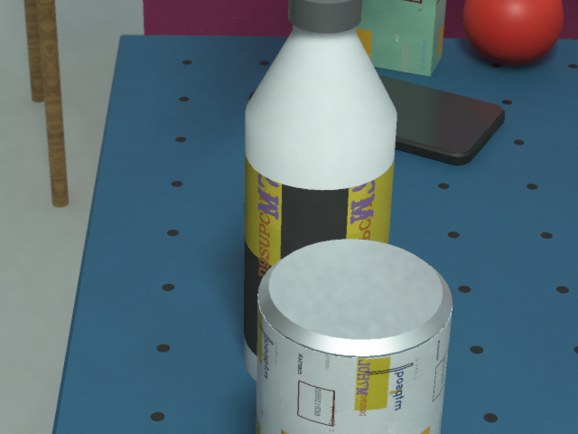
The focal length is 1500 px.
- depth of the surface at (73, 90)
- The surface at (73, 90) sits about 290.1 centimeters away.
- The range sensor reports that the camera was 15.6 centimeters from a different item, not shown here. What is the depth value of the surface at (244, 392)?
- 68.8 centimeters.
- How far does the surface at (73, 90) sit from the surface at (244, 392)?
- That's roughly 227.1 centimeters.
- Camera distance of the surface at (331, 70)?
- Close to 61 centimeters.
